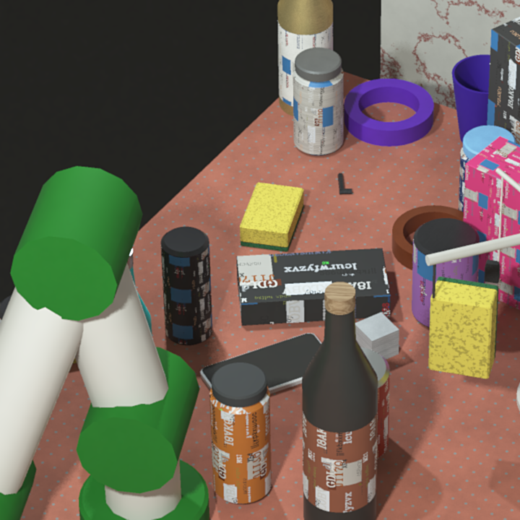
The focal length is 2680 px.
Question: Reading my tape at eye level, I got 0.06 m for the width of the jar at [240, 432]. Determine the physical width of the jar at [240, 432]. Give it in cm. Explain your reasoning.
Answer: Actual size ≈ 6.0 cm (your figure)
Answer: 6.0 cm
